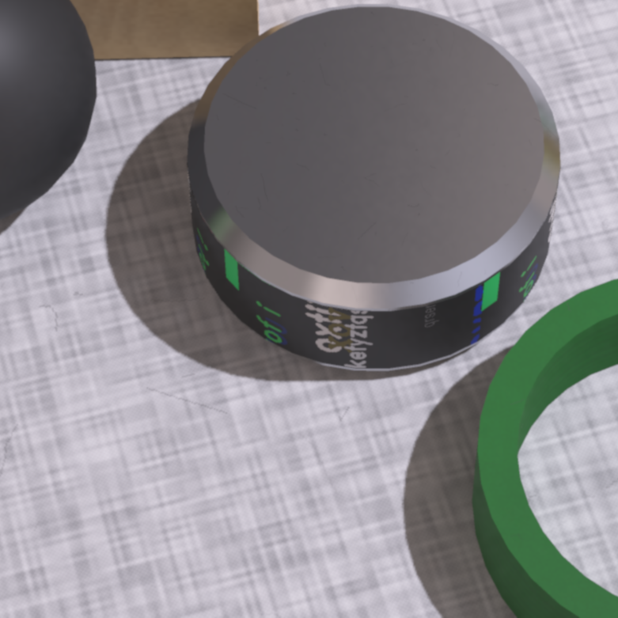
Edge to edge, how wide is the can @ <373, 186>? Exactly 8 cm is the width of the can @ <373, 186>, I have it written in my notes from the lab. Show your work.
True span ≈ 8.0 cm (as stated)
There's nothing to calculate: the width is 8.0 cm.
